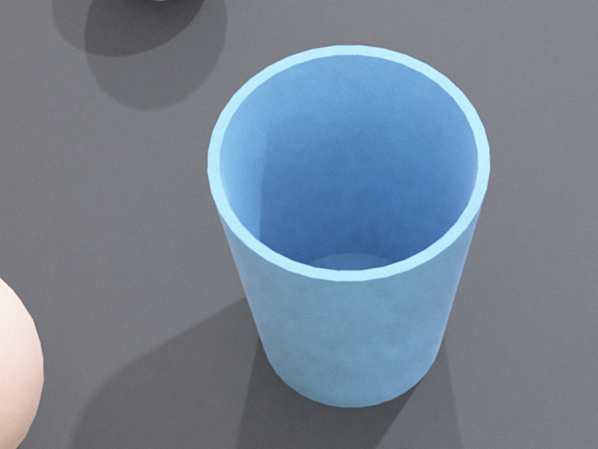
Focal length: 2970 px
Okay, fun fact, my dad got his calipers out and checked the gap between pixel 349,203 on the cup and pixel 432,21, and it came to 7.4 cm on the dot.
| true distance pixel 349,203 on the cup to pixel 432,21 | 7.4 cm |
